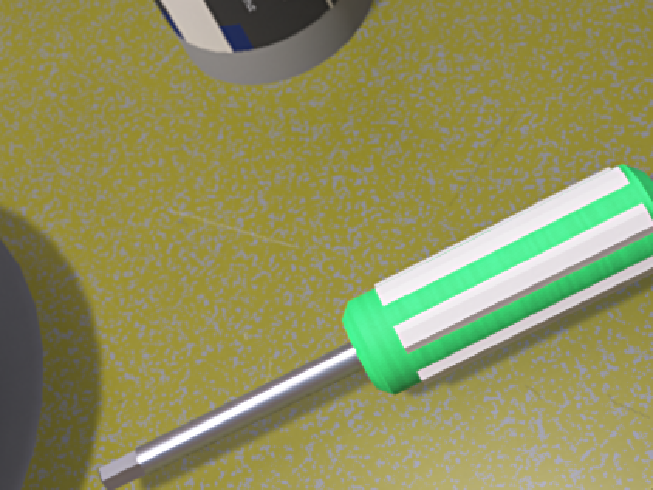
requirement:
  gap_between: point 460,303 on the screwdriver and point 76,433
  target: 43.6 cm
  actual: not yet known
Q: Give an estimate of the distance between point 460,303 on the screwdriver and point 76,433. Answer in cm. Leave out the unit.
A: 10.6
